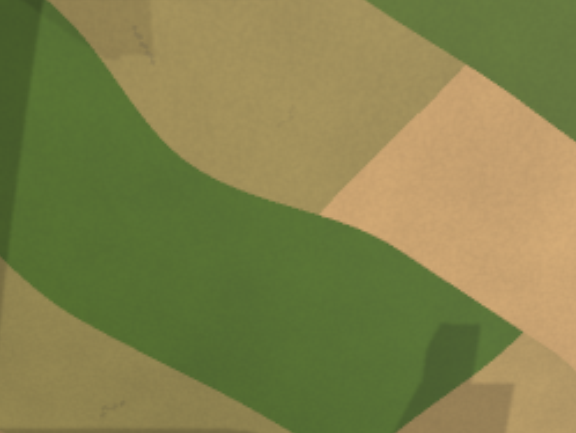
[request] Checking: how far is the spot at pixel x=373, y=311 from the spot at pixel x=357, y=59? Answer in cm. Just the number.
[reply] 4.5
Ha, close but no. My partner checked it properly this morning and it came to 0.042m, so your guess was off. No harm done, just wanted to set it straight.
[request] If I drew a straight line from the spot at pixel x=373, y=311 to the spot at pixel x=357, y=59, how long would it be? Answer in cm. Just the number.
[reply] 4.2
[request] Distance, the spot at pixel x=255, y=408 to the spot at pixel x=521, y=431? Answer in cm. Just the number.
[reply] 4.6
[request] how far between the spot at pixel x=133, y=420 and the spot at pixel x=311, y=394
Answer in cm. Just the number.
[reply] 3.1
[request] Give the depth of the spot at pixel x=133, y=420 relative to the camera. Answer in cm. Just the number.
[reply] 15.7
